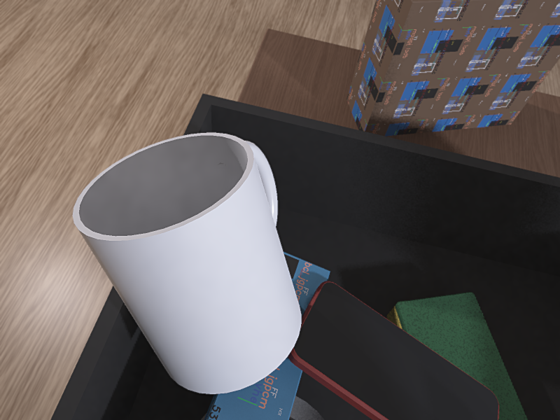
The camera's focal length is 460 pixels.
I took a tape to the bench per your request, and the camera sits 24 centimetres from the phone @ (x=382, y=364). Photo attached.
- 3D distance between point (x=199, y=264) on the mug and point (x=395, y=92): 27.8 centimetres.
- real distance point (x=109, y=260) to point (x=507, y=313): 29.5 centimetres.
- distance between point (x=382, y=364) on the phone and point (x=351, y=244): 13.1 centimetres.
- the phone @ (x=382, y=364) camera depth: 24 centimetres.
